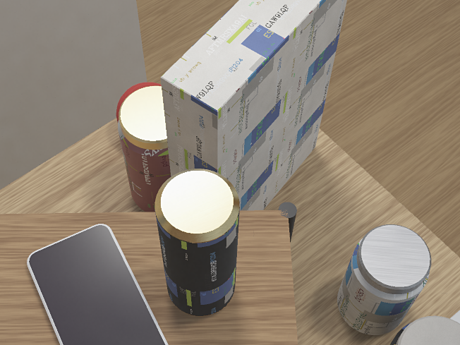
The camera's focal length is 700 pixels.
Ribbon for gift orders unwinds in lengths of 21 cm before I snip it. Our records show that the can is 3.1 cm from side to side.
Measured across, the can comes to 3.1 cm.
